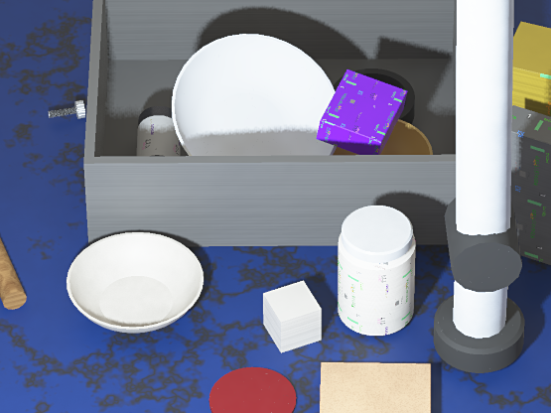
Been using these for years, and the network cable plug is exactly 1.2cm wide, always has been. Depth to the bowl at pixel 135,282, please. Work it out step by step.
Actual size: about 13.8 cm
Edges: (67, 282), (203, 282)
Size in the image = 203 - 67 = 136 px
Focal length: about 3530 px
Depth = focal length * actual size / size in the image = 3530 * 13.8 / 136 = 358.2 cm
